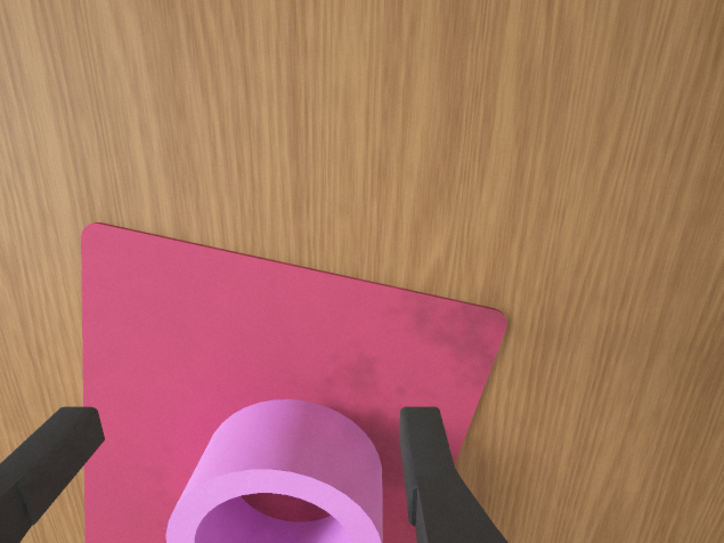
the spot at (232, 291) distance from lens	20.4 cm.
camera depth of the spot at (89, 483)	25 cm.
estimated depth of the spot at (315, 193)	18.9 cm.
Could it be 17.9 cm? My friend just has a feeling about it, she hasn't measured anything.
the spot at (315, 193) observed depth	18.9 cm.
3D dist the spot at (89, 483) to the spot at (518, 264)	27.5 cm.
